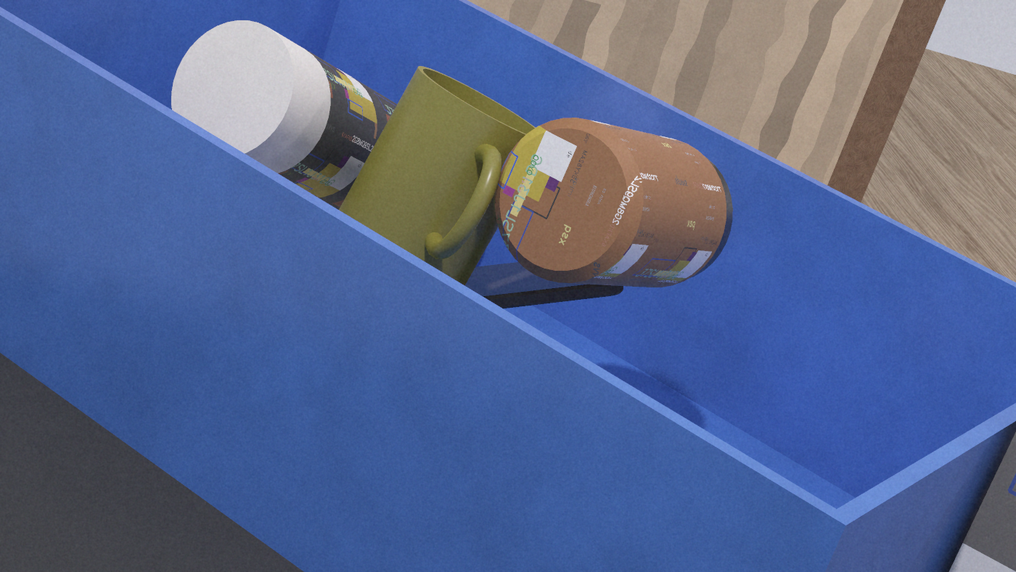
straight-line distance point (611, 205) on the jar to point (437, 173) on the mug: 10.7cm
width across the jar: 8.2cm
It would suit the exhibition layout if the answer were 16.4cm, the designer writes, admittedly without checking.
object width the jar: 8.2cm
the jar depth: 96.2cm
